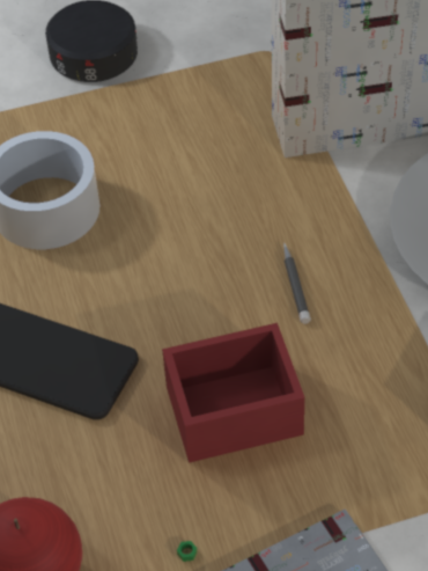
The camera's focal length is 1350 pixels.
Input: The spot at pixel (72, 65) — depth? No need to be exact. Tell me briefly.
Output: Estimated at 128 centimetres.
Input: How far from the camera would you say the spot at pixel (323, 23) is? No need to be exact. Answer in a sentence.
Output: The spot at pixel (323, 23) sits about 111 centimetres away.
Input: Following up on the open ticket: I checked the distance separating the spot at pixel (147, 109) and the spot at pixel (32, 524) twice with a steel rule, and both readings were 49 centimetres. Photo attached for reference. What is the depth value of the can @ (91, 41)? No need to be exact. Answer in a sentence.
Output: It's 129 centimetres away.
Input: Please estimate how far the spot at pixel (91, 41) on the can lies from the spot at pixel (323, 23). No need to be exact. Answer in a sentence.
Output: It comes to 27 centimetres.
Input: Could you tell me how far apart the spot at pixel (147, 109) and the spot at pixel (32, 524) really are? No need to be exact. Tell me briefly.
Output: 49 centimetres, going by the figure you gave.
